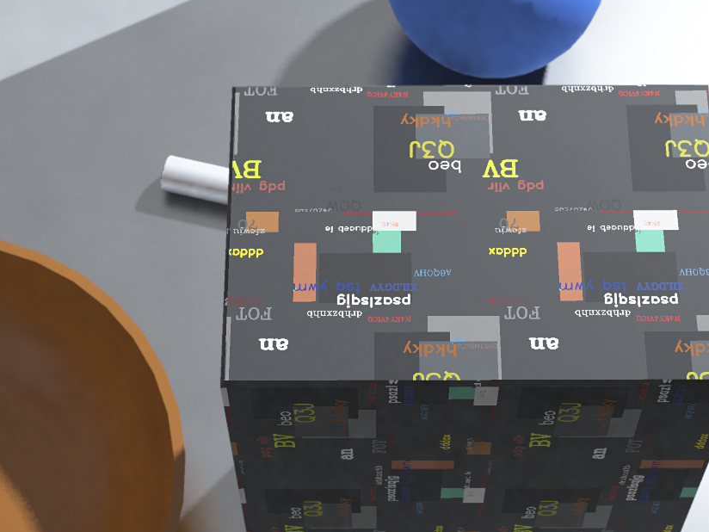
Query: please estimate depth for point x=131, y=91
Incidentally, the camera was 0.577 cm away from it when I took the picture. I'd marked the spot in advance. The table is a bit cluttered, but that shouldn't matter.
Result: It looks closer to 0.577 m, so I'd double-check that 0.577 cm.
